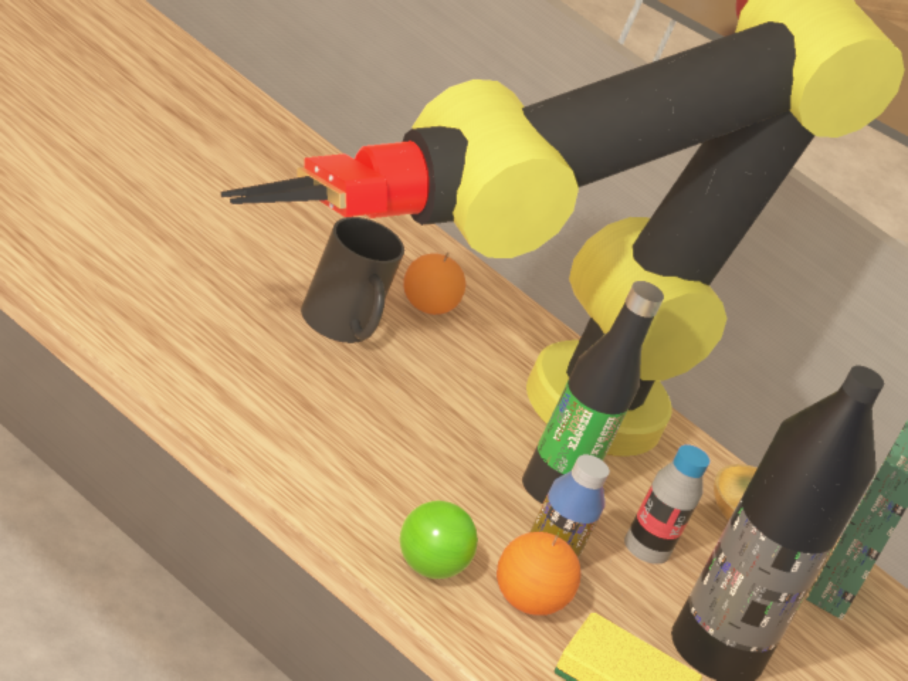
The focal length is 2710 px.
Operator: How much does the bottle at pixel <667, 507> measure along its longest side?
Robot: 0.12 m
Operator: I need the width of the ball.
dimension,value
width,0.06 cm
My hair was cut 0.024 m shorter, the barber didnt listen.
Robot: 0.06 cm can't be right. It looks like about 0.06 m.
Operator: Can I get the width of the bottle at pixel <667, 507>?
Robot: 0.04 m
